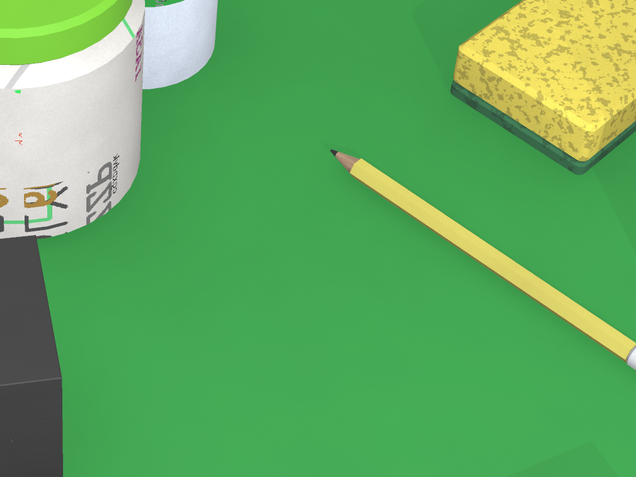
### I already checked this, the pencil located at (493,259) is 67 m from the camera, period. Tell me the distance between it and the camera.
67 m can't be right. It looks like about 66.6cm.

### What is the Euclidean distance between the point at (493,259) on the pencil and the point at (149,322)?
About 12.2cm.

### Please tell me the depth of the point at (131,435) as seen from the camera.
About 60.9cm.

